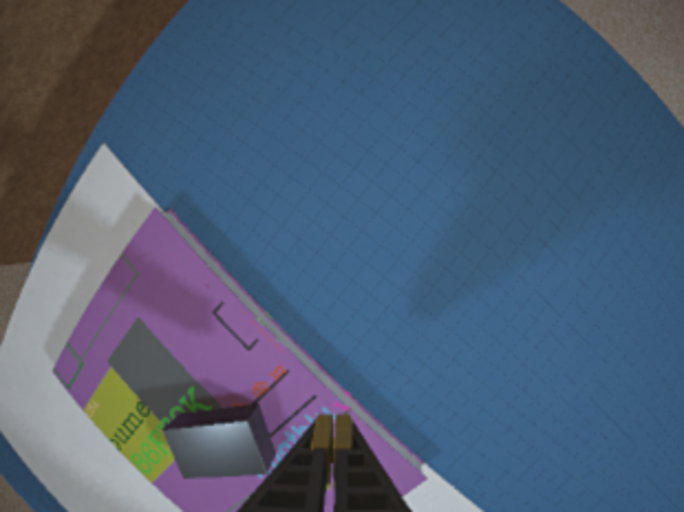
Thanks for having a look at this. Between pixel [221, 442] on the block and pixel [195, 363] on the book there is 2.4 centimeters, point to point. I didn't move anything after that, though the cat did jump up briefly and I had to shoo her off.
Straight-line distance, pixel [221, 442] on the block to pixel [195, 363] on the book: 2.4 centimeters.
